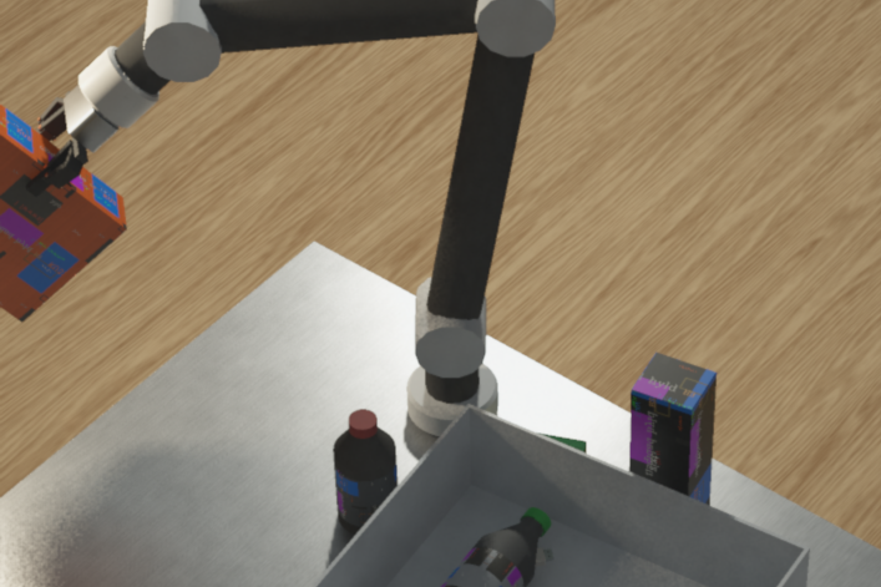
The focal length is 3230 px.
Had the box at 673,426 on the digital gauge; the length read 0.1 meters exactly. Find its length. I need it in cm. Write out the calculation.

Real size = 10.0 cm (given)
So the length is 10.0 cm.
